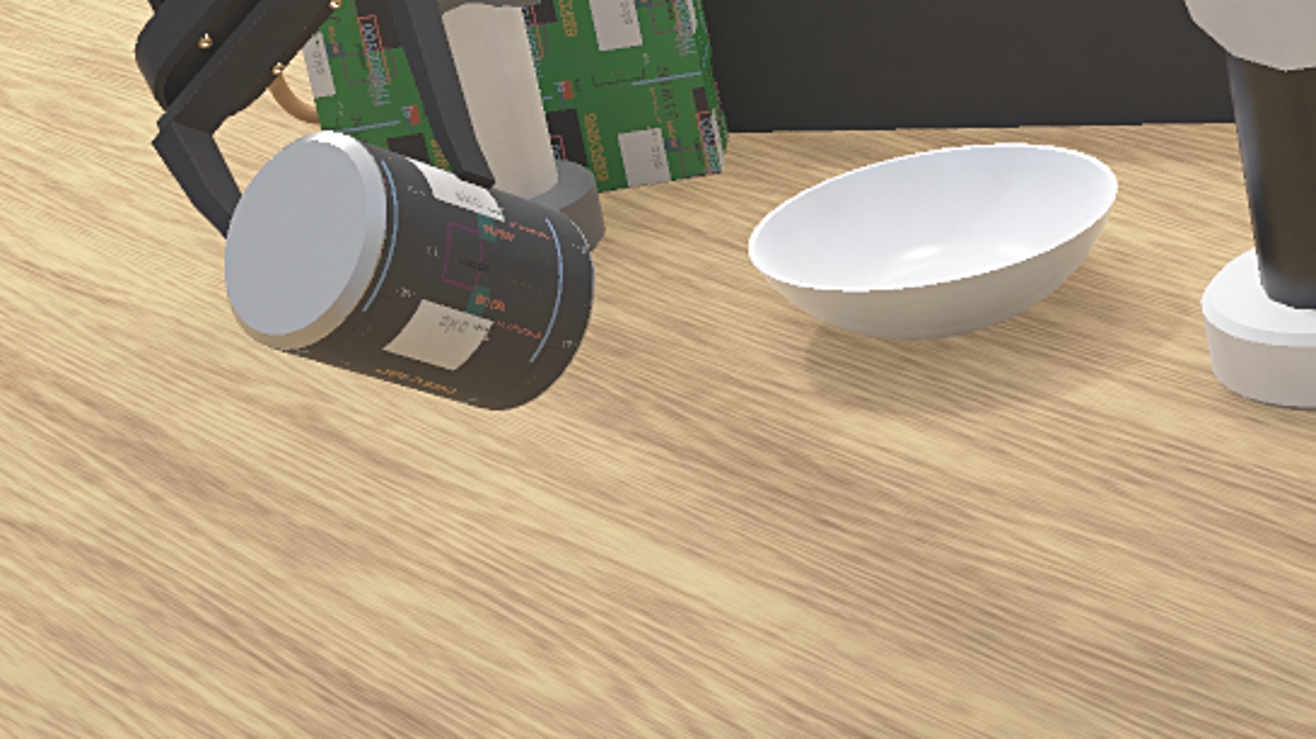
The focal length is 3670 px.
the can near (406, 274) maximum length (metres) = 0.13
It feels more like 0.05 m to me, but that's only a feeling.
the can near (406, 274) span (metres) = 0.13
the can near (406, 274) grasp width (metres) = 0.07
